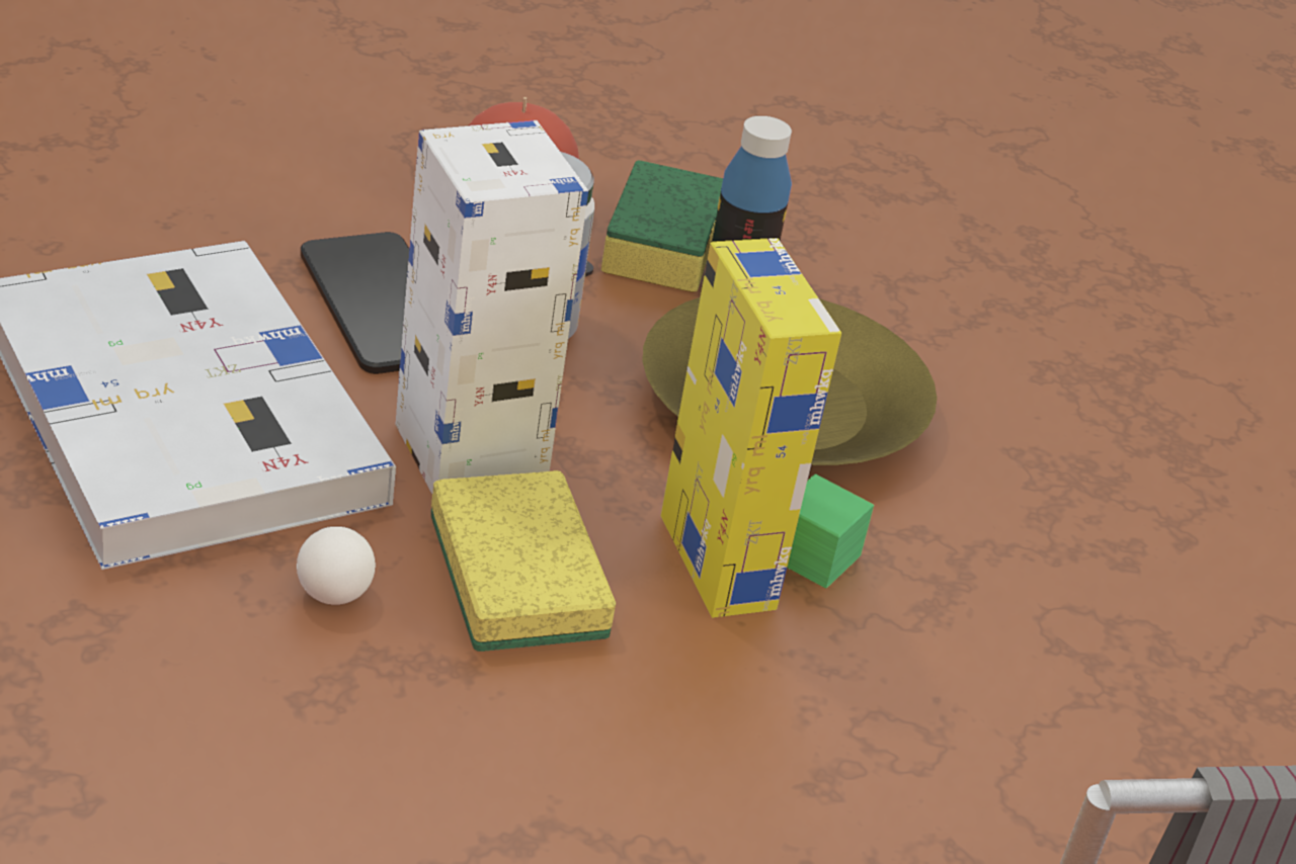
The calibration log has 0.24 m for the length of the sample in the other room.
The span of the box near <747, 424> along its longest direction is 0.2 m.
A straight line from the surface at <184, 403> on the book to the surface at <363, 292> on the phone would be 0.181 m long.
